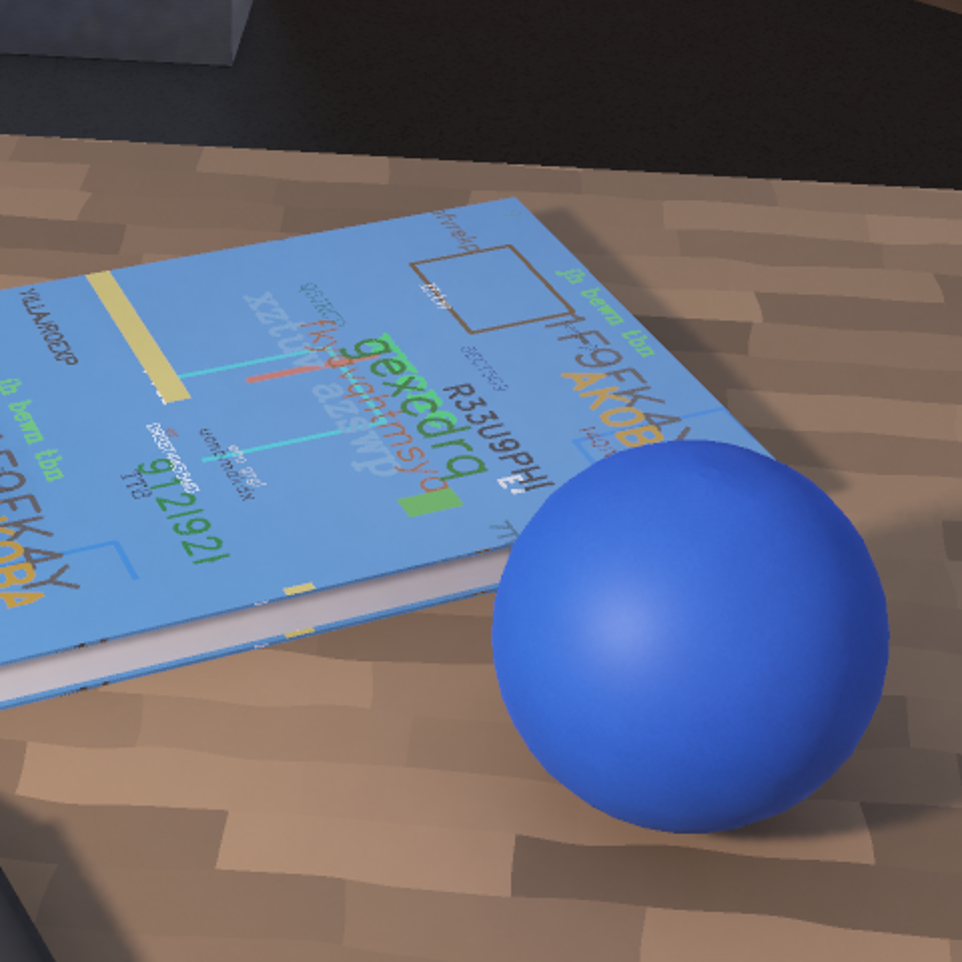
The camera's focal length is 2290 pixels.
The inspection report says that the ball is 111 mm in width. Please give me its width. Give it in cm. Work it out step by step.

Physical size = 11.1 cm (given)
Answer: 11.1 cm
